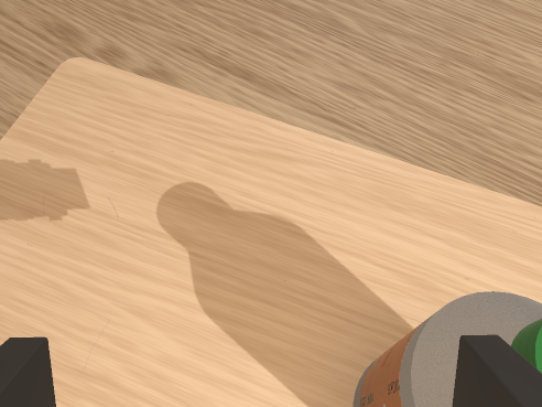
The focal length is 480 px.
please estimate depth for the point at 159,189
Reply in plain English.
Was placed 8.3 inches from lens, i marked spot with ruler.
According to the information above, 8.3 inches.

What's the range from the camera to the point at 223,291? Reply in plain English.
7.5 inches.

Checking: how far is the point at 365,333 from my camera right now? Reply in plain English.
The depth is 7.3 inches.

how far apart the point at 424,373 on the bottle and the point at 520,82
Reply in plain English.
It comes to 7.7 inches.

